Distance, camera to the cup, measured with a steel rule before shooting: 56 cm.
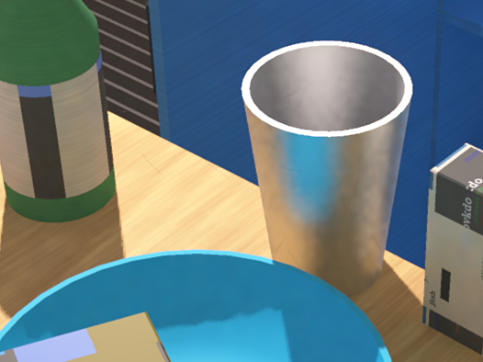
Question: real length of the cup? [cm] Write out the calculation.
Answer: Depth = 56.0 cm (as stated)
Endpoints: (296, 266), (335, 41)
Size in the image = sqrt((335 - 296)^2 + (266 - 41)^2) = 228 px
Focal length: about 1530 px
Physical size = depth * size in the image / focal length = 56.0 * 228 / 1530 = 8.3 cm
